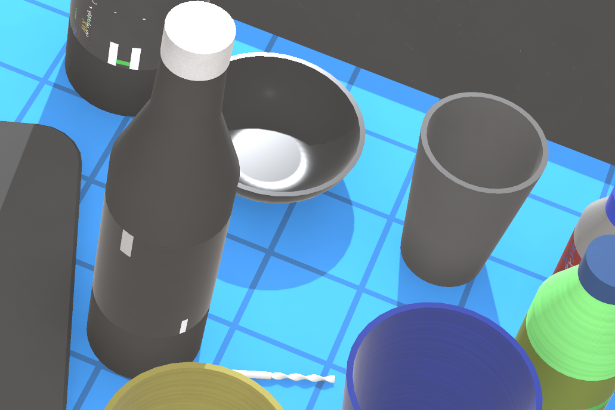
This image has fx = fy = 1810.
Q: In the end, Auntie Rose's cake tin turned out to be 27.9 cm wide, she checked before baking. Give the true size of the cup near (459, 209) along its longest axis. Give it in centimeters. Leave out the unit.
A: 10.9
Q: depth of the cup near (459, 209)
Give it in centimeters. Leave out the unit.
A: 91.4
